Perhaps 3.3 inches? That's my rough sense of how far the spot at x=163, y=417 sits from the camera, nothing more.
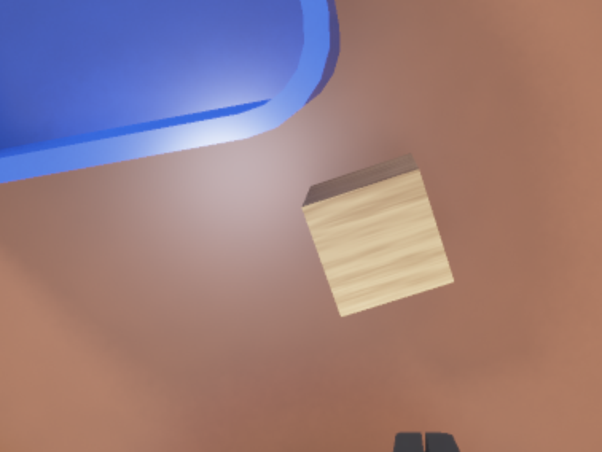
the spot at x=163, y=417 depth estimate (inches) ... 10.7
